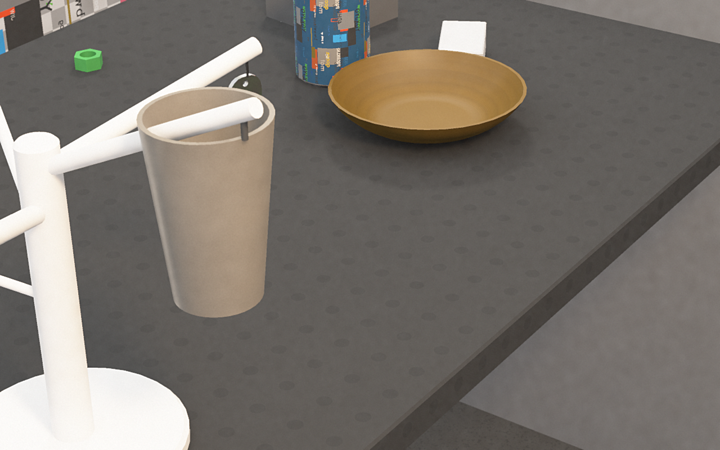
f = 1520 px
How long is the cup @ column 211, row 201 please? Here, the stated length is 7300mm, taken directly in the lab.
About 127mm, going by the photo. Is 7300mm a typo?
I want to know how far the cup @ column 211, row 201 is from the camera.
Roughly 804mm
